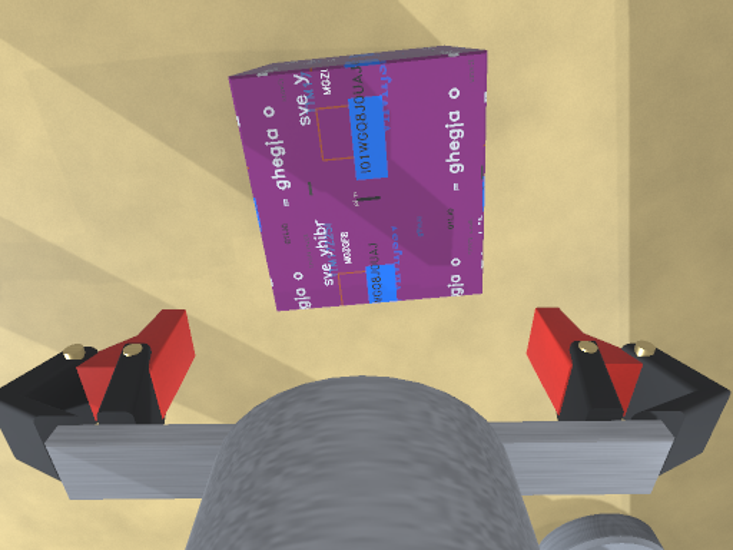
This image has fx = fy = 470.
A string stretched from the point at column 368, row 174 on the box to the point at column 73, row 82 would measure 0.148 metres.
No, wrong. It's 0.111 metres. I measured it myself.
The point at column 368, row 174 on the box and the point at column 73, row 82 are 0.111 metres apart.
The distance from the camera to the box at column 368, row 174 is 0.107 metres.
